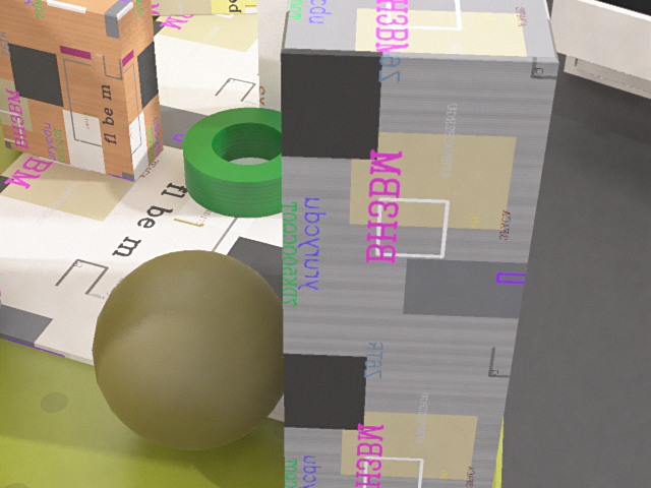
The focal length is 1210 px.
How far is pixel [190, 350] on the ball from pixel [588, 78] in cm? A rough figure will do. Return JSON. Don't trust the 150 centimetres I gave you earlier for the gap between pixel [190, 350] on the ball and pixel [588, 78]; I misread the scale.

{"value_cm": 175}

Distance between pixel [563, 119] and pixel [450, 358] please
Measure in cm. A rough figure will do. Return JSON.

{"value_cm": 168}

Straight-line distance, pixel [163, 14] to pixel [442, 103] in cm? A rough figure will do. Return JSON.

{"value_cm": 41}

